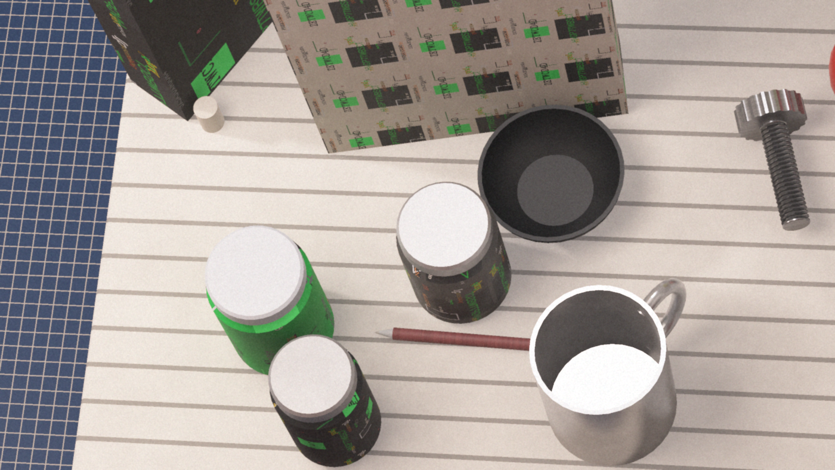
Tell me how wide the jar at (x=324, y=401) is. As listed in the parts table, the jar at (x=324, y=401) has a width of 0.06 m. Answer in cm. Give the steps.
True span ≈ 6.0 cm (from the question)
No estimate is needed, so the answer is 6.0 cm.
